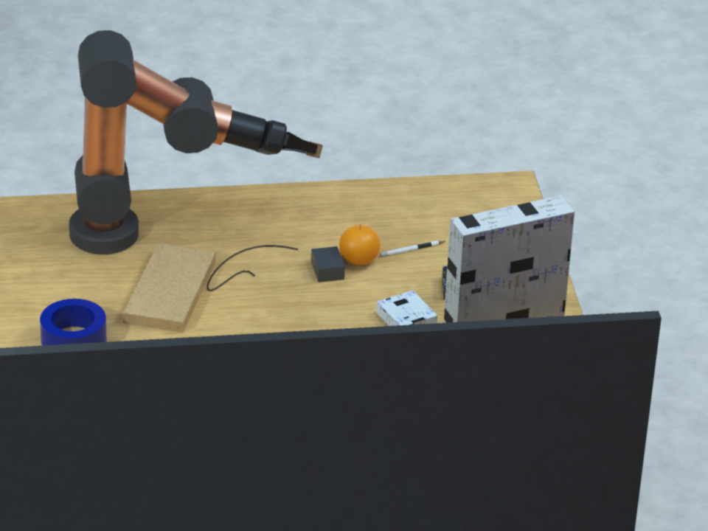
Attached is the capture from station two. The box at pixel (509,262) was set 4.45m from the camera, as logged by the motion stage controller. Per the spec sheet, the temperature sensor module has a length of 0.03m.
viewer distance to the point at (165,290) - 4.65m.
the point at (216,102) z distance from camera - 4.71m.
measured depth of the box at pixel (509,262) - 4.45m.
